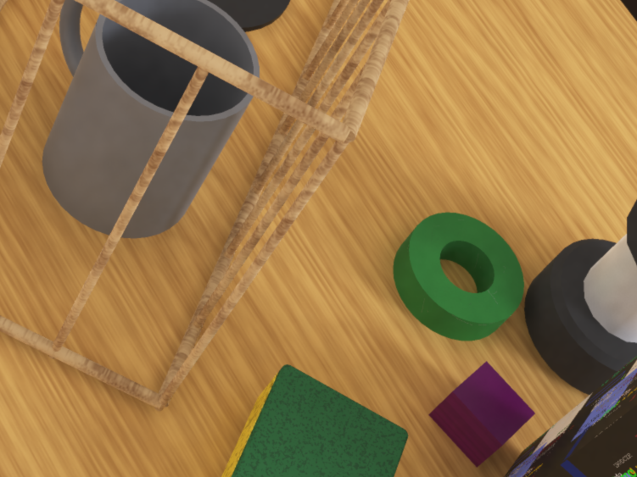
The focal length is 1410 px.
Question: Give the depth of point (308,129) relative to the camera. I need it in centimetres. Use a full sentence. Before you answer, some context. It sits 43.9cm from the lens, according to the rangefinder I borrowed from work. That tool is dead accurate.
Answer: In camera coordinates, point (308,129) has a depth of 43.9cm.

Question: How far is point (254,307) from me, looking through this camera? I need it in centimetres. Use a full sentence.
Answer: Relative to the camera, point (254,307) sits at a depth of 49.6cm.

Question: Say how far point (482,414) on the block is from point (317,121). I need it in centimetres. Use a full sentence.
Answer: The distance from point (482,414) on the block to point (317,121) is 17.9cm.

